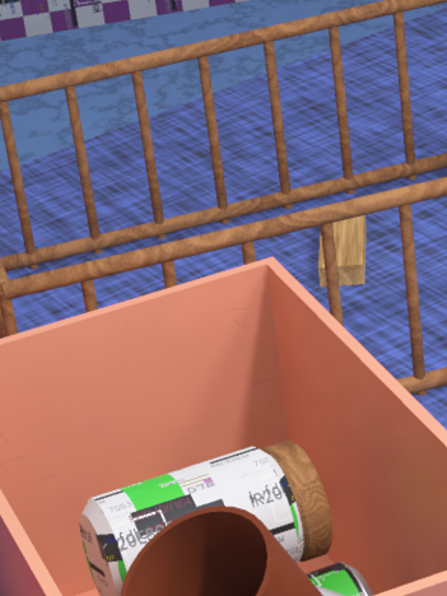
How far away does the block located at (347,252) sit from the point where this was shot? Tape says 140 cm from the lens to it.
140 cm

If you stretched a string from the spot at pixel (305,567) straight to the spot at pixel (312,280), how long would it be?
32.6 cm

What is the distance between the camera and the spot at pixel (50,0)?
389.7 cm

